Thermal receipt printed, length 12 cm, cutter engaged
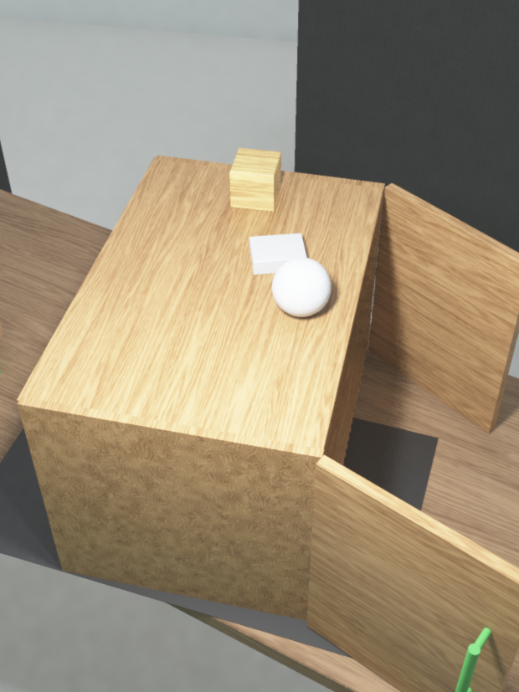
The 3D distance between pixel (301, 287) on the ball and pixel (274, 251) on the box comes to 11.5 cm.
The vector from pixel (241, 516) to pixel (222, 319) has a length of 22.1 cm.
